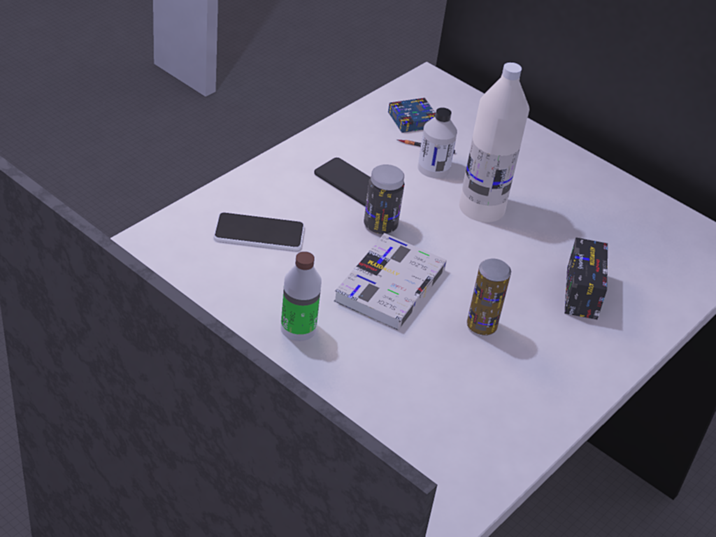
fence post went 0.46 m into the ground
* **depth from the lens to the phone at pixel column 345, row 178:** 2.29 m
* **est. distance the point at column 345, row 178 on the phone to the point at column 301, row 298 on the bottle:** 0.44 m
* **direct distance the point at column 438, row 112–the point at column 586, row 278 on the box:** 0.44 m
